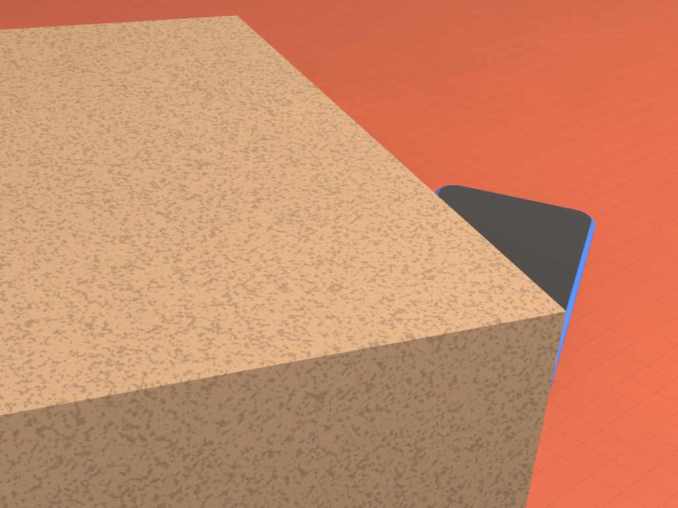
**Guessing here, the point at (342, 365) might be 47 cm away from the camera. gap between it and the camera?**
30.6 cm

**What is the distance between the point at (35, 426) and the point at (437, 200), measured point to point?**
15 cm

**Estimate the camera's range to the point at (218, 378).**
29.2 cm

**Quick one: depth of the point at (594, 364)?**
49.4 cm

